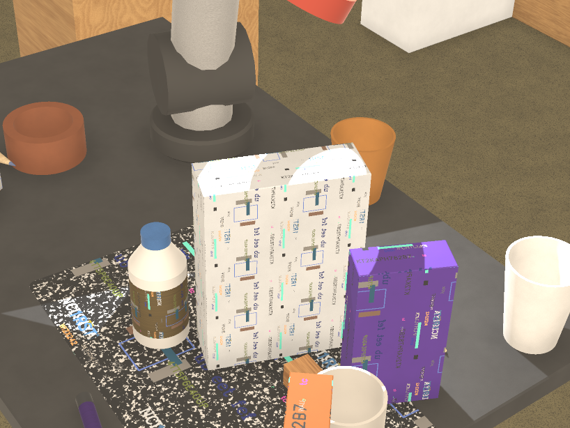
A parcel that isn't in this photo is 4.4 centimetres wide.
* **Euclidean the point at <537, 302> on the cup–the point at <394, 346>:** 16.6 centimetres.
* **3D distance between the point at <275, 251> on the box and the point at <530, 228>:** 141.2 centimetres.
